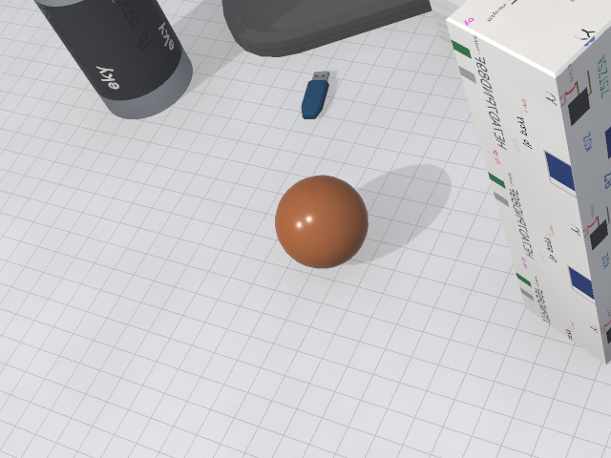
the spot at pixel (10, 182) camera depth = 56 cm
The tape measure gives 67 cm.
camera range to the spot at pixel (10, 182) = 67 cm
